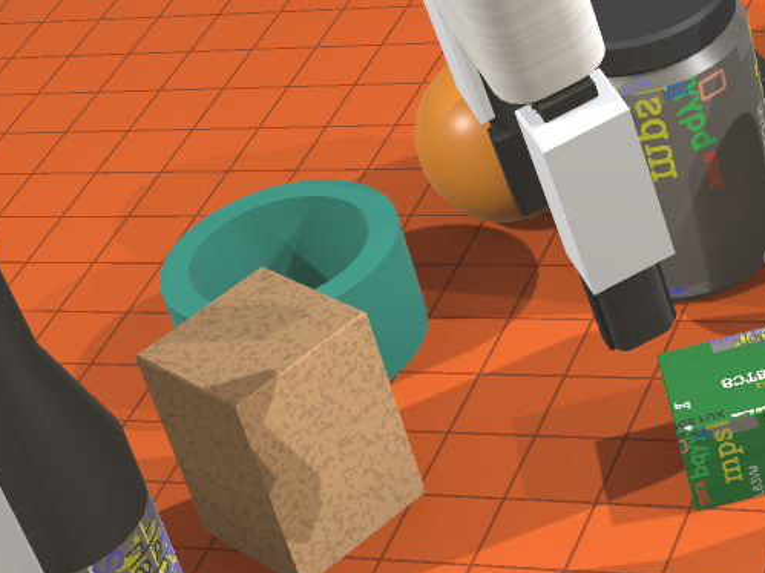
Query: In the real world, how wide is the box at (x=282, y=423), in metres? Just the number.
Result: 0.087
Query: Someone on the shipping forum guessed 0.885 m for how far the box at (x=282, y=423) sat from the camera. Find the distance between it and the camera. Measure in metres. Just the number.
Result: 0.886
